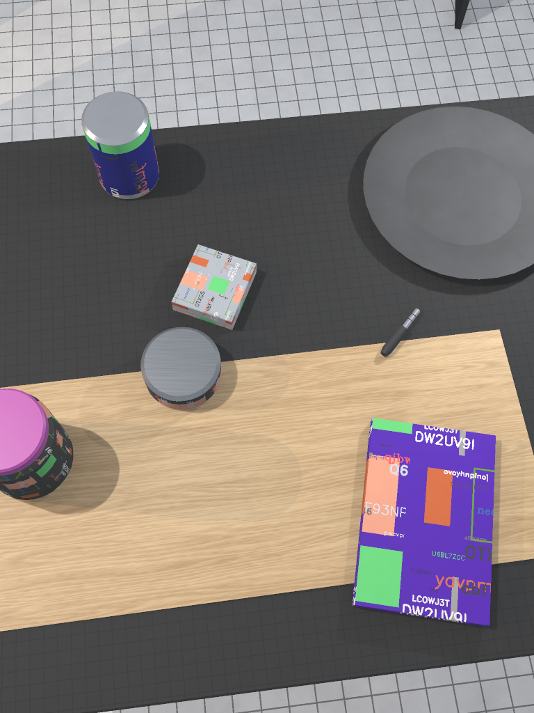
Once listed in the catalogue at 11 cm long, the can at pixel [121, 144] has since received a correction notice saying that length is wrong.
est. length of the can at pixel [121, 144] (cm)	12
